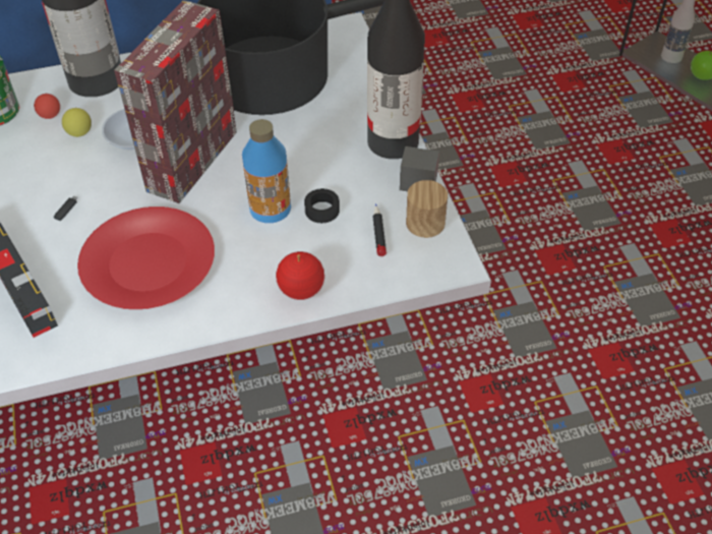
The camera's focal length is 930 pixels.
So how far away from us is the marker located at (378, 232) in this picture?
123.2 centimetres
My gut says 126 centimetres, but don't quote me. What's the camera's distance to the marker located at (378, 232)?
123.2 centimetres
